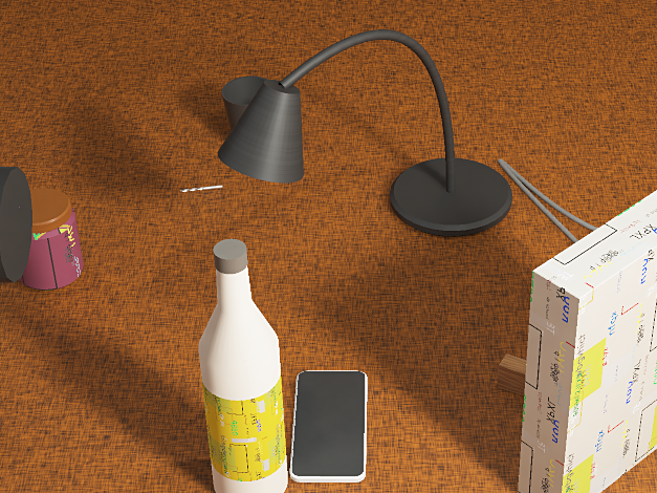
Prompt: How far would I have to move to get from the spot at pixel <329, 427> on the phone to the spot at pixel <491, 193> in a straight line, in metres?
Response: Roughly 0.44 meters

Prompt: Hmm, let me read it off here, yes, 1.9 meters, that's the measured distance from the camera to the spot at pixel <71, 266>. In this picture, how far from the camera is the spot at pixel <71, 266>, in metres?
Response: 1.9 meters

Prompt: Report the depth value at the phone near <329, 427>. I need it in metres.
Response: Roughly 1.69 meters

